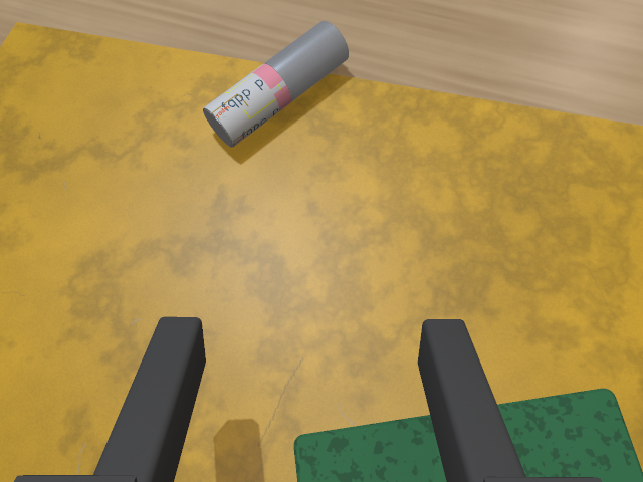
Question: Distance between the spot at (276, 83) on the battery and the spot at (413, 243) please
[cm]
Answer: Approximately 9 centimetres.

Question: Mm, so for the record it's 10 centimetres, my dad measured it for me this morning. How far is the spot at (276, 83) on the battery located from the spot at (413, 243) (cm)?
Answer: Straight line: 10 centimetres.

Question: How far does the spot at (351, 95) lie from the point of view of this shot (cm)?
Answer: That's 28 centimetres.

